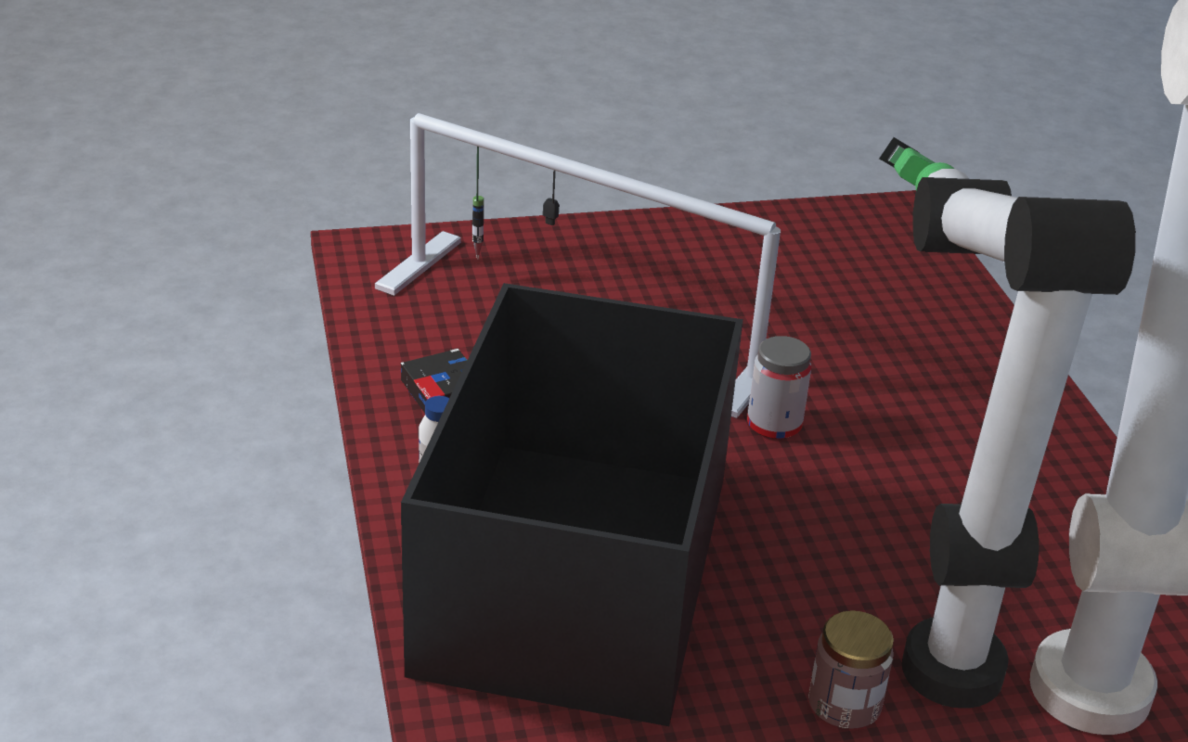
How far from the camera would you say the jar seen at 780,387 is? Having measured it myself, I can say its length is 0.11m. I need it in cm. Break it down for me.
Real size = 11.0 cm (as stated)
Edge pixels: (772, 438), (786, 337)
Size in pixels = √((786 − 772)² + (438 − 337)²) = 102 px
Focal length ≈ 1660 px
Distance = focal length × real size / size in pixels = 1660 × 11.0 / 102 = 179.0 cm
